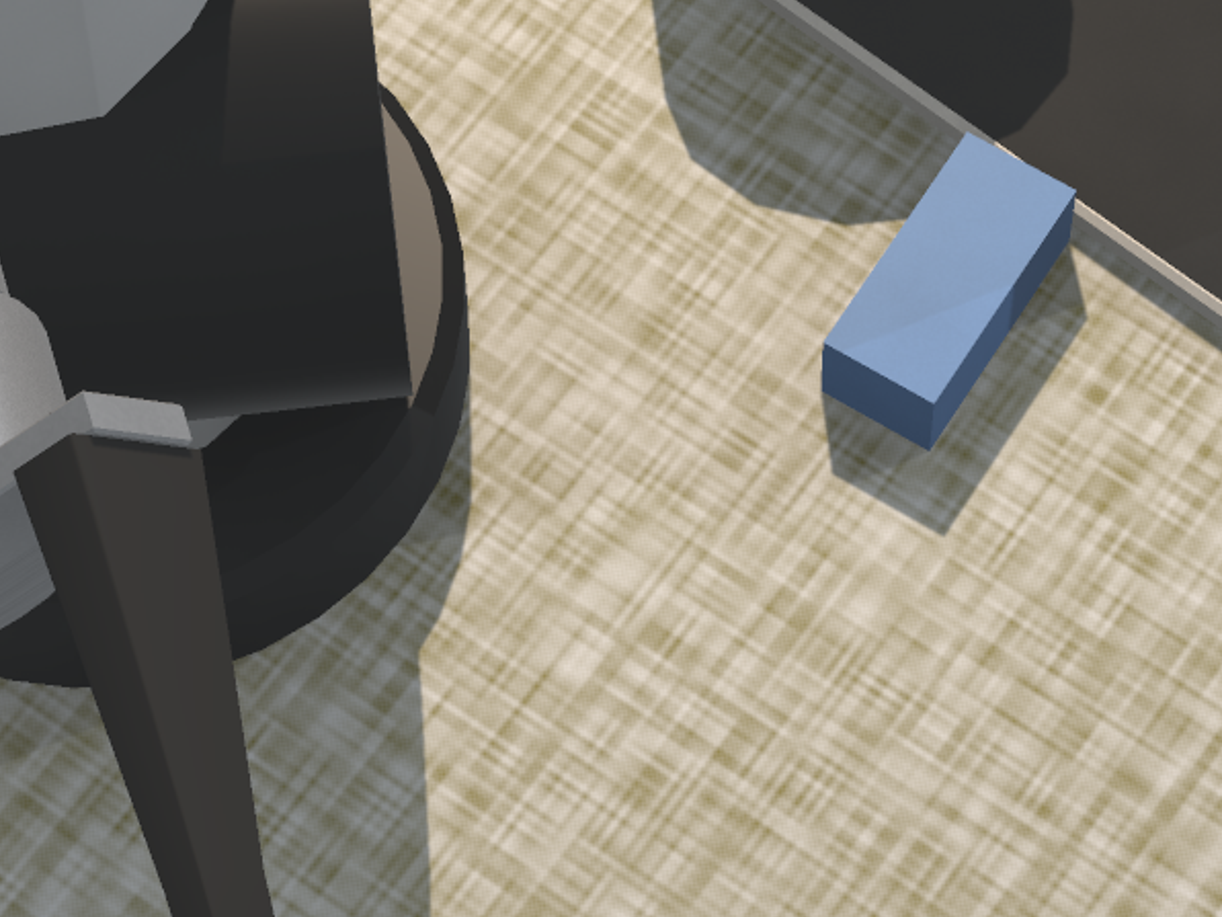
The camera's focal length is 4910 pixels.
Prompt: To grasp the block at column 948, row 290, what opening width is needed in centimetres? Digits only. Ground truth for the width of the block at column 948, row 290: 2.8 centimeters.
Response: 2.8

